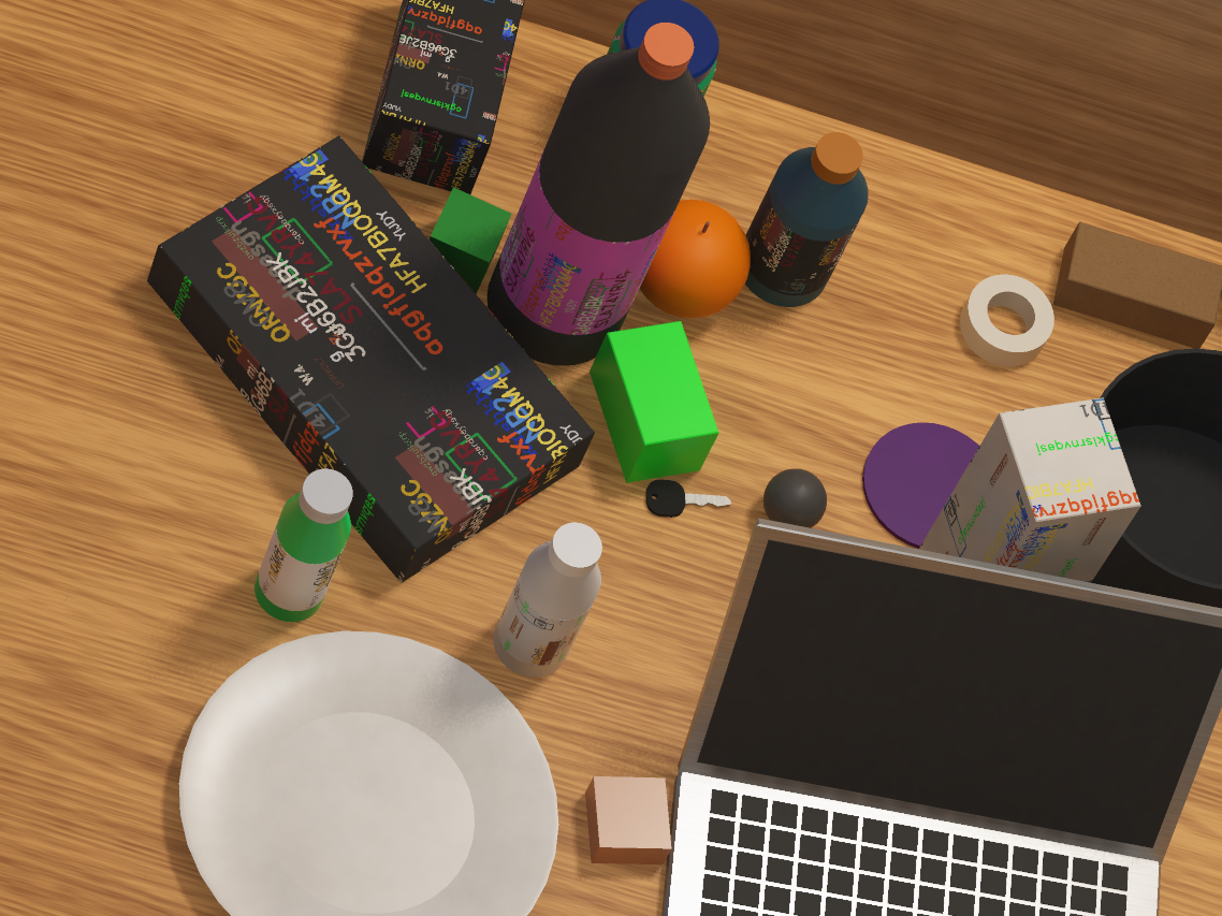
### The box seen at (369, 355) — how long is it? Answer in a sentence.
The span of the box seen at (369, 355) along its longest direction is 26 centimetres.

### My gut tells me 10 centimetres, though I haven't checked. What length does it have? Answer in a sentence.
Along its longest axis, the box seen at (369, 355) measures 26 centimetres.

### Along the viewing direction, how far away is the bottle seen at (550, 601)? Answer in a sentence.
The camera sees the bottle seen at (550, 601) at a depth of 344 centimetres.

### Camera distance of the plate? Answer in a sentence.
The range from the camera to the plate is 345 centimetres.

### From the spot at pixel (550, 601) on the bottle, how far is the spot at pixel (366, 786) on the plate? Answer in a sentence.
A string stretched from the spot at pixel (550, 601) on the bottle to the spot at pixel (366, 786) on the plate would measure 16 centimetres.

